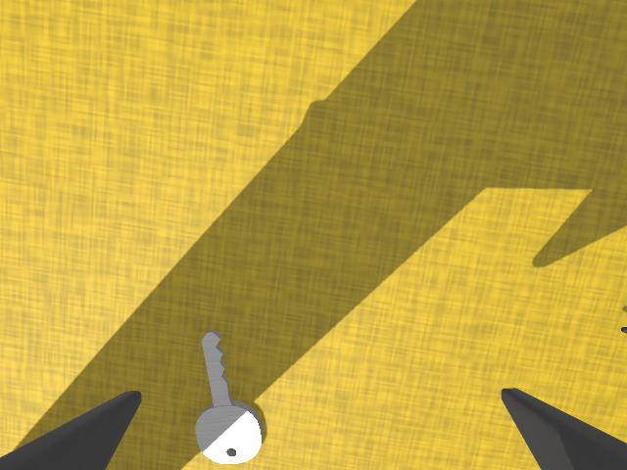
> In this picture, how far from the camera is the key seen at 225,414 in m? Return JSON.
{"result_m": 0.18}
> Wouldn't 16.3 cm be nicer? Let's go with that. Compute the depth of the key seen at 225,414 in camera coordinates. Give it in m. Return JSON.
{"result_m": 0.18}
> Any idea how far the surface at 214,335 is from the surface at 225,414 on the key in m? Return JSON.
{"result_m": 0.033}
